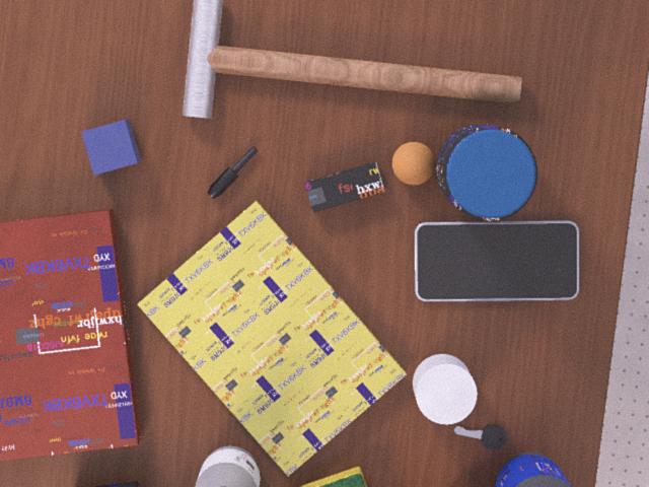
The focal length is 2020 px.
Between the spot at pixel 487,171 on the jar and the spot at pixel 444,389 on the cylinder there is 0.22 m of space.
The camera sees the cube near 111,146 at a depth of 1.91 m.
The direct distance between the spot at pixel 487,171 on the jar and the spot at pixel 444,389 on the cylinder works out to 0.22 m.
